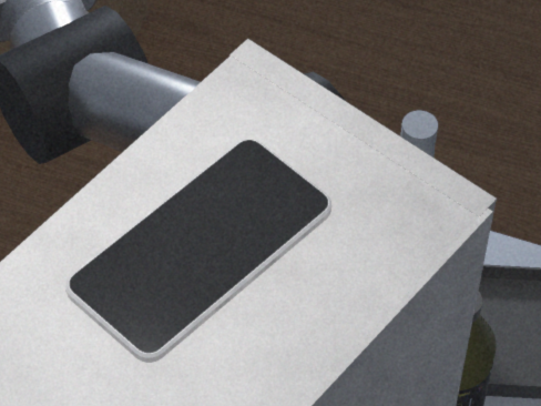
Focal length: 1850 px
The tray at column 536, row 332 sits 169 centimetres from the camera.
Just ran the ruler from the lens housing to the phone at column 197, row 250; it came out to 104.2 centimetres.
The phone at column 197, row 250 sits 104.2 centimetres from the camera.
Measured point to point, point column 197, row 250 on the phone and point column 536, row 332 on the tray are 71.4 centimetres apart.
